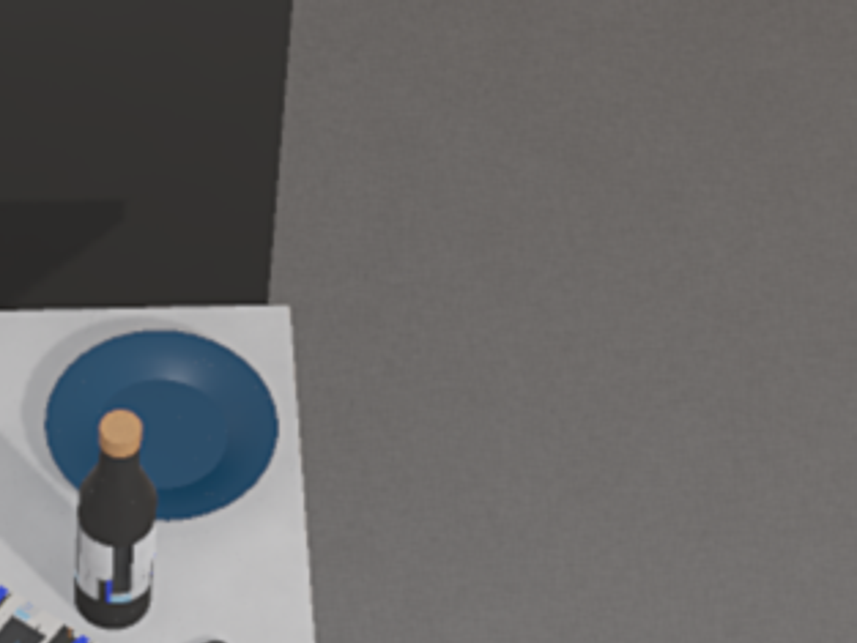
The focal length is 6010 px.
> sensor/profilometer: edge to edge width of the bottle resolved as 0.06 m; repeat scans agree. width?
0.06 m
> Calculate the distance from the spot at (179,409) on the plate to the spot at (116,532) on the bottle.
About 0.26 m
